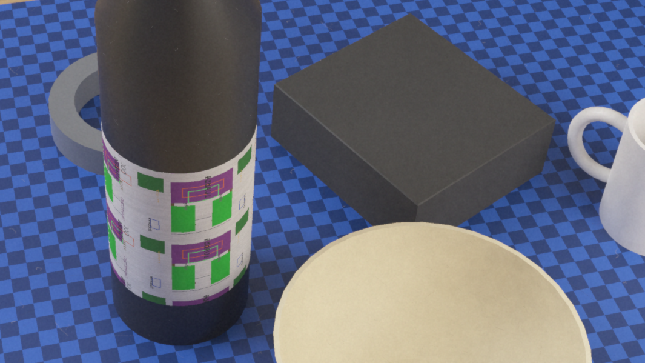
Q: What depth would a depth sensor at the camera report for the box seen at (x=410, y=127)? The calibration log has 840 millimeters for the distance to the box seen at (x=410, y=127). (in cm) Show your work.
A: Distance = 84.0 cm (given)
There's nothing to calculate: the depth is 84.0 cm.
